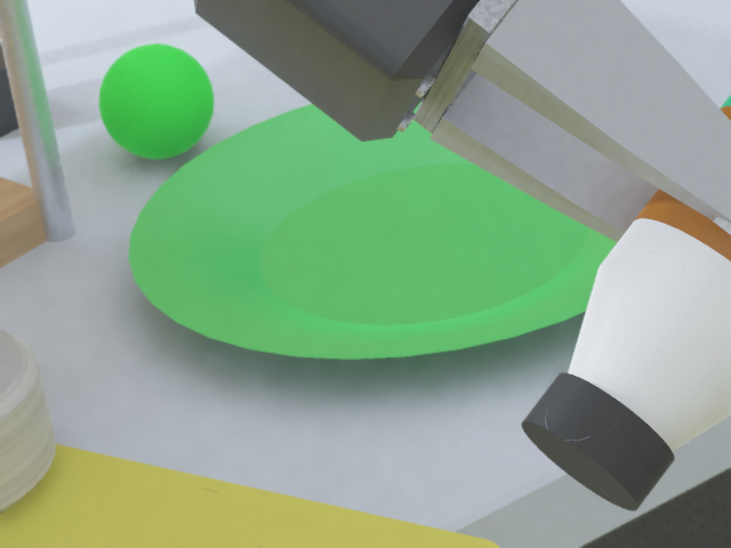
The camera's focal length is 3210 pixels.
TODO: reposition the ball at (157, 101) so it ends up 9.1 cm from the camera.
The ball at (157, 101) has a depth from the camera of 108.7 cm.
